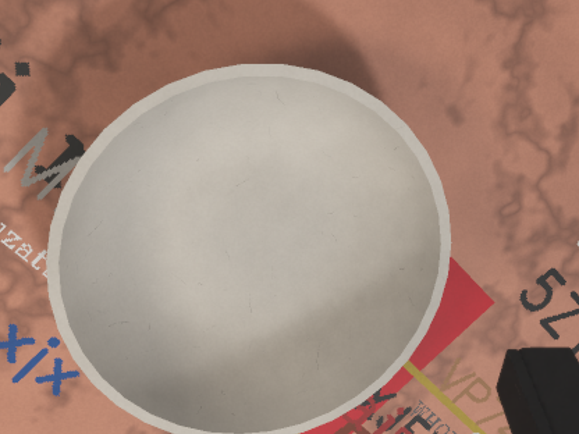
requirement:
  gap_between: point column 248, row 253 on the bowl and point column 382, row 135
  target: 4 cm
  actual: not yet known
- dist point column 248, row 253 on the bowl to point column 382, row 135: 6 cm
